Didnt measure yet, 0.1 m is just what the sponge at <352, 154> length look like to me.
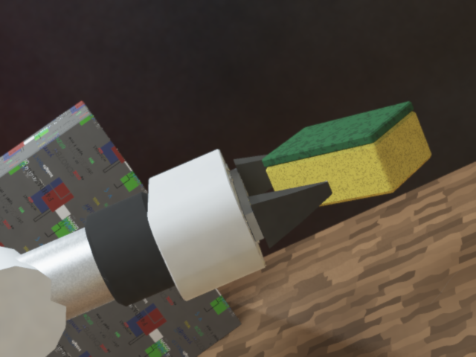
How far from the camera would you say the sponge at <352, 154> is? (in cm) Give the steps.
Real size ≈ 10.0 cm
Endpoints: (270, 179), (425, 140)
Apparent size = √((425 − 270)² + (179 − 140)²) = 160 px
Focal length ≈ 1080 px
Distance = focal length × real size / apparent size = 1080 × 10.0 / 160 = 67.5 cm
